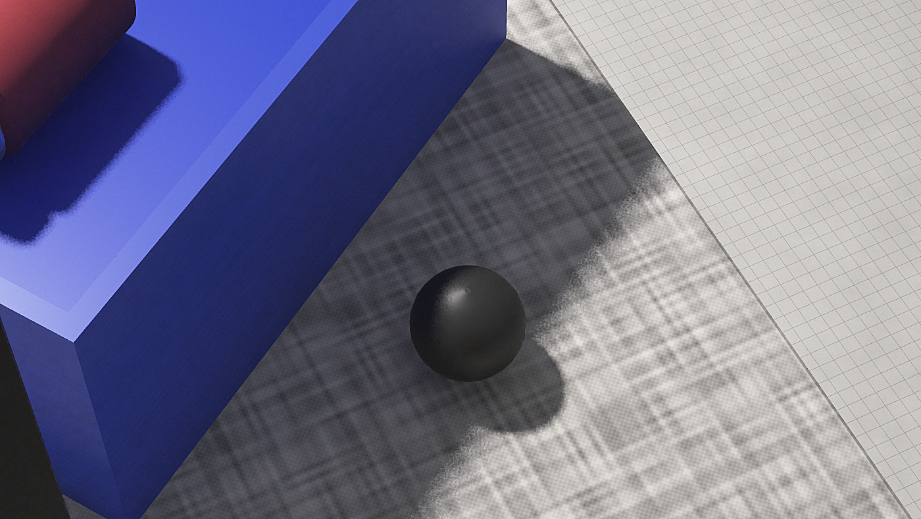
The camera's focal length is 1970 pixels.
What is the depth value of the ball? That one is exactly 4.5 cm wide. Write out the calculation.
True size ~ 4.5 cm (your figure)
Edge pixels: (410, 323), (525, 323)
Size in pixels = 525 - 410 = 115 px
Distance = focal length * true size / size in pixels = 1970 * 4.5 / 115 = 77.1 cm
